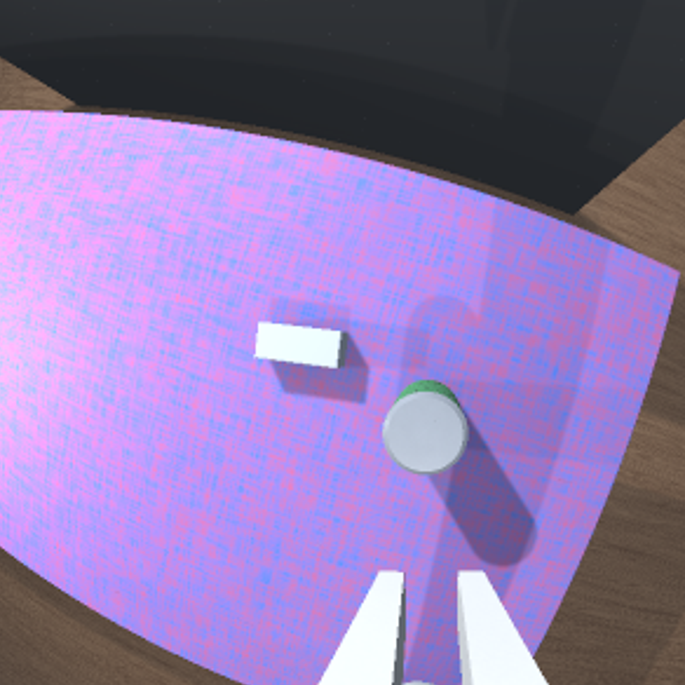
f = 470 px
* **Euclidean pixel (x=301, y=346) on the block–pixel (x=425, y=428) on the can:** 158 mm
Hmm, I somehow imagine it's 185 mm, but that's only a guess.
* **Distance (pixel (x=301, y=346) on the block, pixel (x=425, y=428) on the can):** 158 mm
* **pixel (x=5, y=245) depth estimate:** 583 mm
